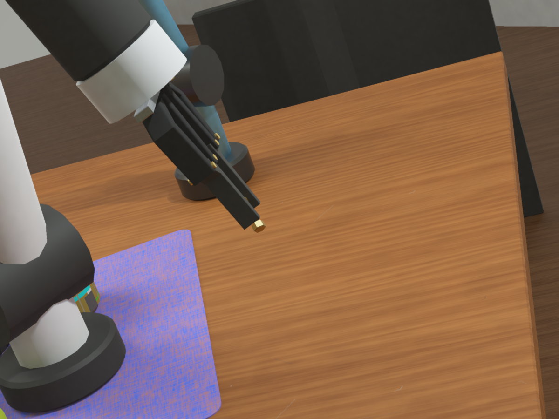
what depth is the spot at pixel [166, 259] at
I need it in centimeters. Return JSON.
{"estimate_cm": 135.5}
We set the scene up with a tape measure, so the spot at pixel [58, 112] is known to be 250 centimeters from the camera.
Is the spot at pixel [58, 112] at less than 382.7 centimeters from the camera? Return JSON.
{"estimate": true}
